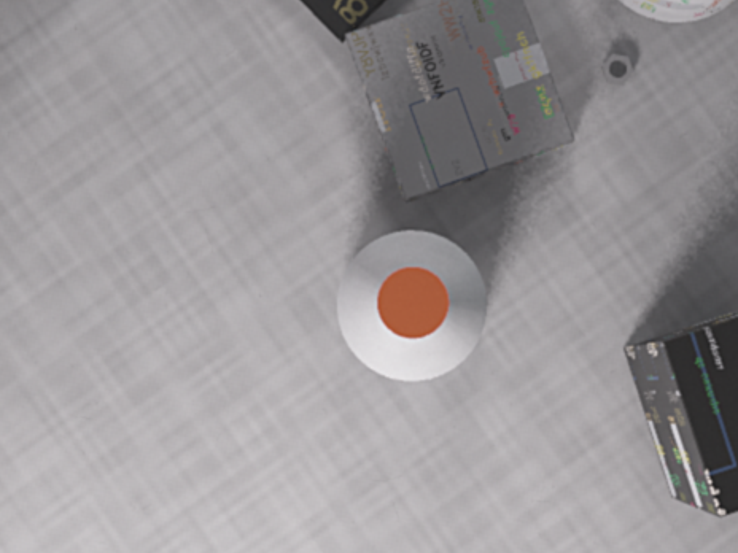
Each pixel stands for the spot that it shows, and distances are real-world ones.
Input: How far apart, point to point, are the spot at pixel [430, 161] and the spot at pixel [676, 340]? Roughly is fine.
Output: 0.2 meters
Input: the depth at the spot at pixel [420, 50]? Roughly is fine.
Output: 1.4 meters
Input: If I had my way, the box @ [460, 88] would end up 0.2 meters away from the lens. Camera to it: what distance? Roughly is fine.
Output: 1.4 meters
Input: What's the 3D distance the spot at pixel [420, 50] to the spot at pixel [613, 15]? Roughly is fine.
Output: 0.1 meters
